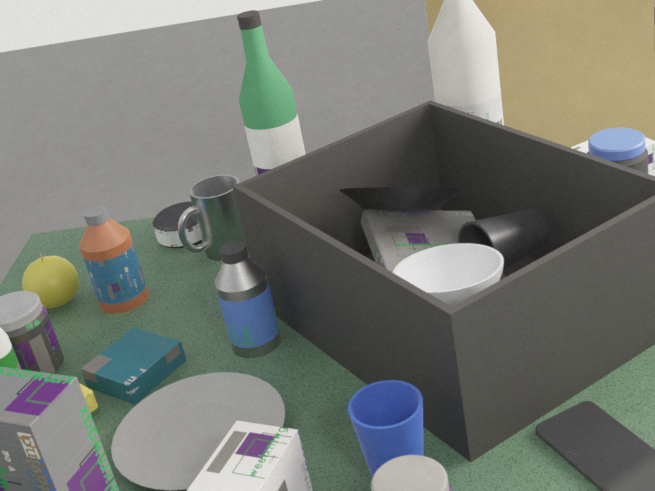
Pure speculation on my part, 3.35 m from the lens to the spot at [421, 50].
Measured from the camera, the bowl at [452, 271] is 1.1 m away.
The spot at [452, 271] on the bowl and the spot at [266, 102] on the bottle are 0.39 m apart.
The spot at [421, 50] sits 4.51 m from the camera.
